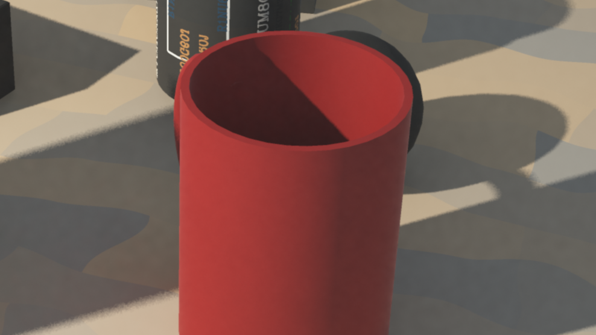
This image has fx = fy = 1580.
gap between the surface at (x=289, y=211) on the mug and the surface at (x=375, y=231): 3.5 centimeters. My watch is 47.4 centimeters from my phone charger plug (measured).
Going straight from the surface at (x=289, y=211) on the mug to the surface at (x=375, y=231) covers 3.5 centimeters.
